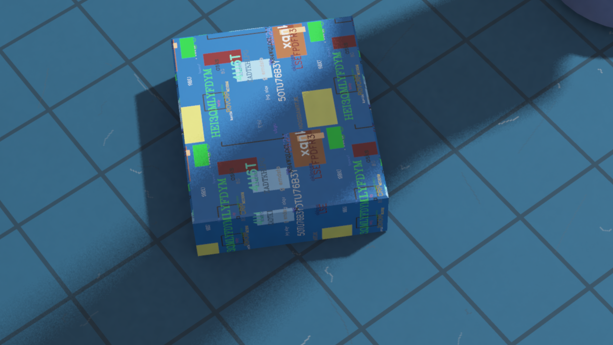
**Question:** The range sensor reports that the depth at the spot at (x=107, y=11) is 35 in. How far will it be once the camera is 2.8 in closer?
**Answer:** 32.2 in.

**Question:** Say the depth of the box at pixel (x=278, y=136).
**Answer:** Approx. 31.4 in.

